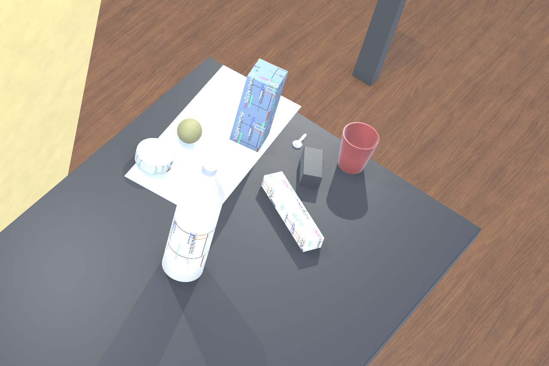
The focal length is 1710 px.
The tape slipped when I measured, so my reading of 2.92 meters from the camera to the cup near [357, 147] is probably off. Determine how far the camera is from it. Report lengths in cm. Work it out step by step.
Physical span ≈ 7.5 cm
Endpoints: (340, 145), (373, 151)
Span in pixels = √((373 - 340)² + (151 - 145)²) = 34 px
Distance from the camera = focal length · physical span / span in pixels = 1710 · 7.5 / 34 = 377.2 cm
